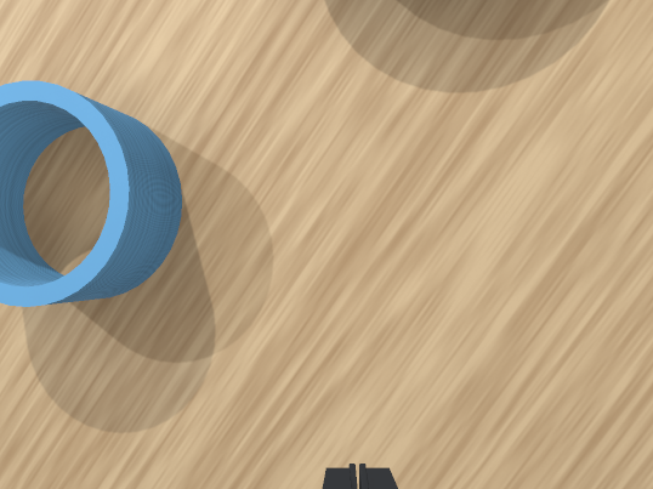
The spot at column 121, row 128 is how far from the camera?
25.8 cm

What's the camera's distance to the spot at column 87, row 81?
30.3 cm

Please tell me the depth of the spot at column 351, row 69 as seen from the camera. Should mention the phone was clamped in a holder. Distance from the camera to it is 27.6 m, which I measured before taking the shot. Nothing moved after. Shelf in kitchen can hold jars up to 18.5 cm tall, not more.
About 27.6 cm, going by the photo. Is 27.6 m a typo?

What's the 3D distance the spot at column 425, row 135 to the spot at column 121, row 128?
12.8 cm

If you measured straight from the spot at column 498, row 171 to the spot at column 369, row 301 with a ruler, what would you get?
7.9 cm

